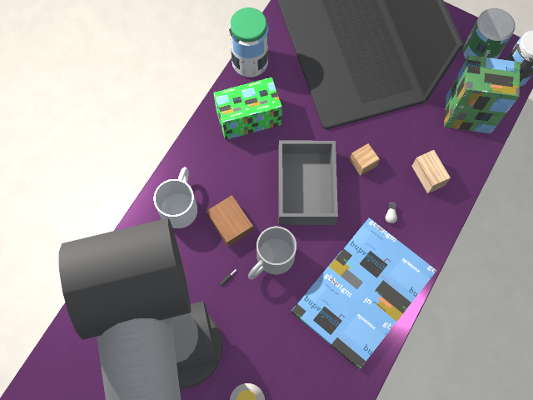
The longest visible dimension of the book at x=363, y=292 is 0.23 m.
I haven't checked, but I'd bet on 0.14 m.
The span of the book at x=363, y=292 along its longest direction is 0.23 m.
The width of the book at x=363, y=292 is 0.16 m.
